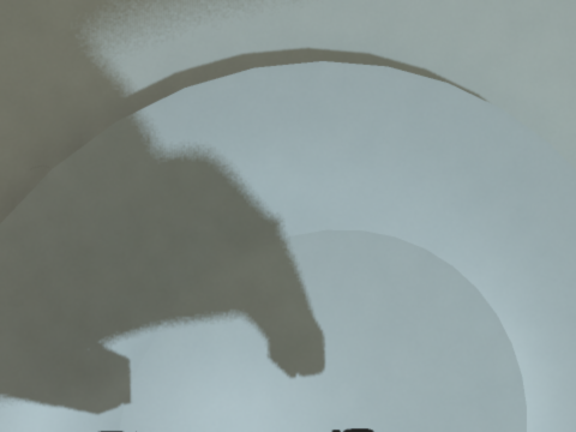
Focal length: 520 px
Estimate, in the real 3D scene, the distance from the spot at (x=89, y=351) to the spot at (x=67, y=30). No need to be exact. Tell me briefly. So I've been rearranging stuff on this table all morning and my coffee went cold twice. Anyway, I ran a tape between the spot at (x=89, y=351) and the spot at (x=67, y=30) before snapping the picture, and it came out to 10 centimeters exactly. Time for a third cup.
Straight line: 10 centimeters.

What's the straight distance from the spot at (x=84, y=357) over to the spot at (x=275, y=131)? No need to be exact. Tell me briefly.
Straight line: 9 centimeters.

